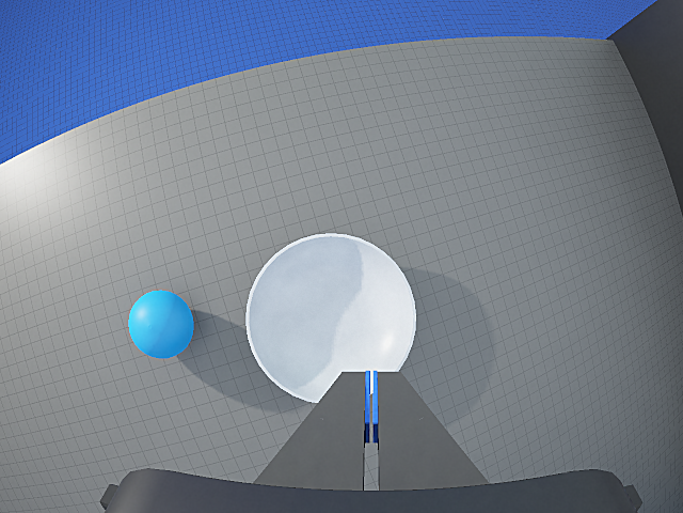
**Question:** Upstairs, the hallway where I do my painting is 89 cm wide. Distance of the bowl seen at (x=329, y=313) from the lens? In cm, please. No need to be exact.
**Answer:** 41

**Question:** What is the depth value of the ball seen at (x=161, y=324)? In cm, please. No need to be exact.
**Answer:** 32

